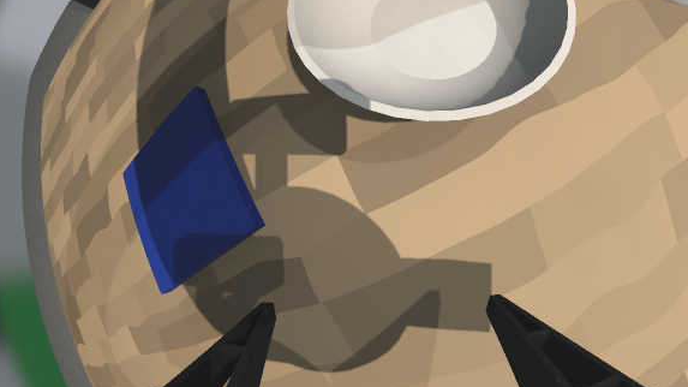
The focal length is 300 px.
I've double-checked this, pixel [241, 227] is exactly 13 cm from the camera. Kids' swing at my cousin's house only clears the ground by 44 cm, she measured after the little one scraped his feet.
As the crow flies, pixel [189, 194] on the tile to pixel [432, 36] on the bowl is 14 cm.
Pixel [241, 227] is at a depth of 13 cm.
